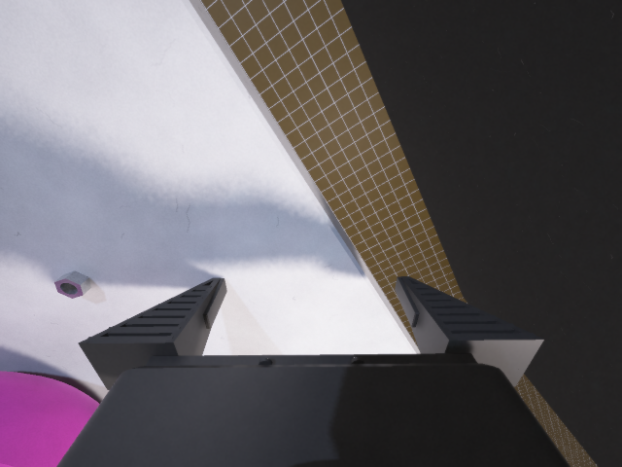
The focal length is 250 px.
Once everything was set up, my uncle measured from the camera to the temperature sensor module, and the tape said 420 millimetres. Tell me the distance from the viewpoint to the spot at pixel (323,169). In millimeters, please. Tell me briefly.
Close to 923 millimetres.
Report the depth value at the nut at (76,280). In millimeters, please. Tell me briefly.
137 millimetres or so.
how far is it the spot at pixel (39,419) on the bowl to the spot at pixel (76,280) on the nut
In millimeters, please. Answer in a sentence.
I'd say 81 millimetres.
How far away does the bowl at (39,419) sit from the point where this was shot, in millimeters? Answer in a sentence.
It's roughly 140 millimetres from the lens.
